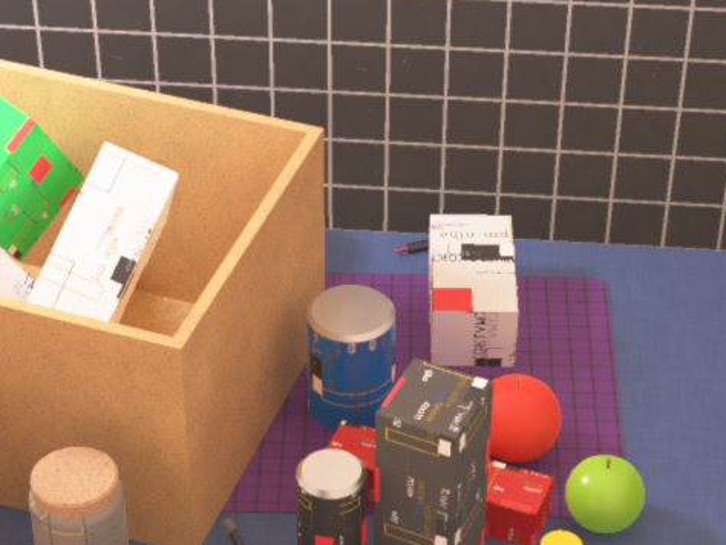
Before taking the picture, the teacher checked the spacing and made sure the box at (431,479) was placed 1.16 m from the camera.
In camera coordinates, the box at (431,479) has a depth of 1.16 m.
